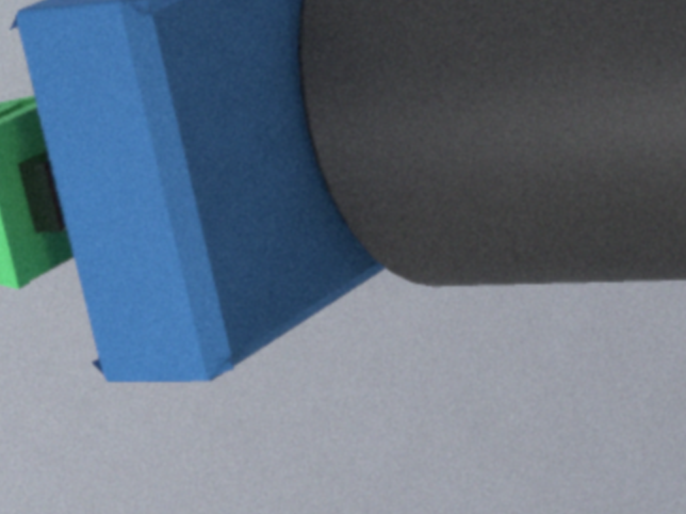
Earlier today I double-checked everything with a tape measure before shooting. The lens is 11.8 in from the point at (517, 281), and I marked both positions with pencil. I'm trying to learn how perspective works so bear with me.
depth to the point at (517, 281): 11.8 in.
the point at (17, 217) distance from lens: 11.3 in.
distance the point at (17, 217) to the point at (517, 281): 2.2 in.
